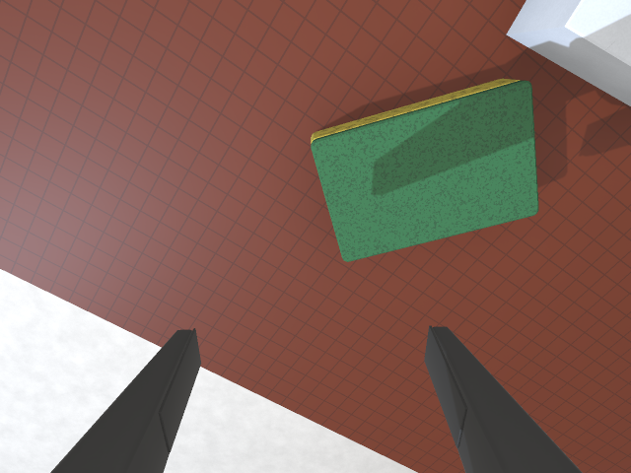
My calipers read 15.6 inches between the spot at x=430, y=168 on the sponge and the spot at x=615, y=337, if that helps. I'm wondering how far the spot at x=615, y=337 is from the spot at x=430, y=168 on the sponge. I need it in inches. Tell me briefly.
I get 15.6 inches.

